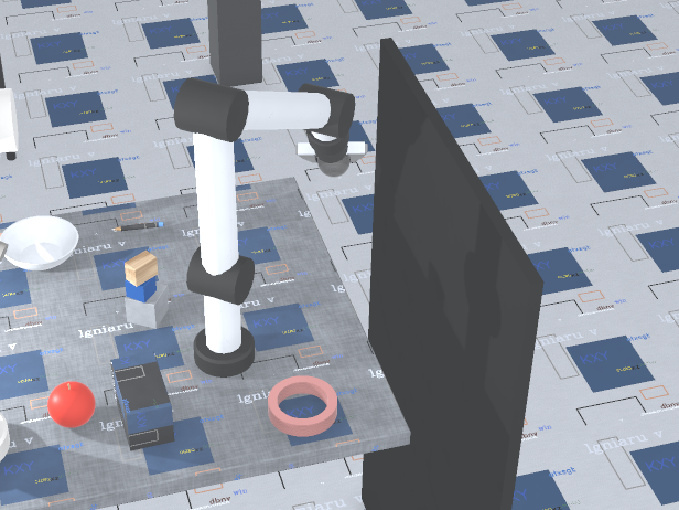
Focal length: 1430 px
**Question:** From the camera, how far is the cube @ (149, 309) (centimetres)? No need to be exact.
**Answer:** 223 cm

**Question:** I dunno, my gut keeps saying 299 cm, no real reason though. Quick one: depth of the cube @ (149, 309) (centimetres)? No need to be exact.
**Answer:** 223 cm

